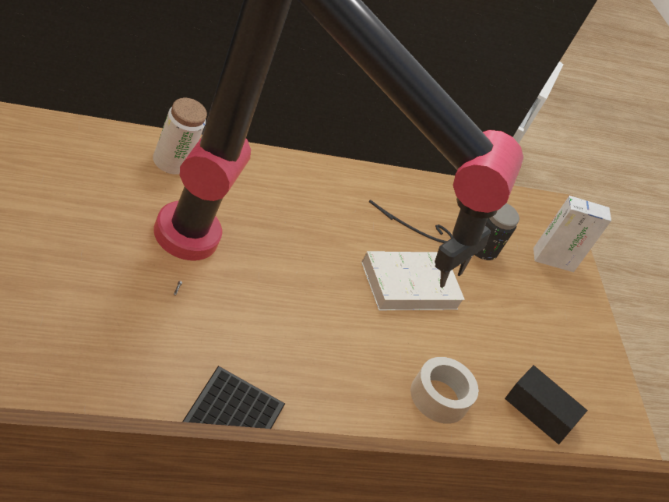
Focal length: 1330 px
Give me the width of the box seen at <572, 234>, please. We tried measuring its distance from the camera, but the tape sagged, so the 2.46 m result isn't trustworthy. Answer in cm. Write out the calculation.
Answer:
Depth ~ 268.4 cm
Edge pixels: (552, 221), (591, 247)
Size in pixels = sqrt((591 - 552)**2 + (247 - 221)**2) = 47 px
True size = depth * size in pixels / focal length = 268.4 * 47 / 1330 = 9.5 cm
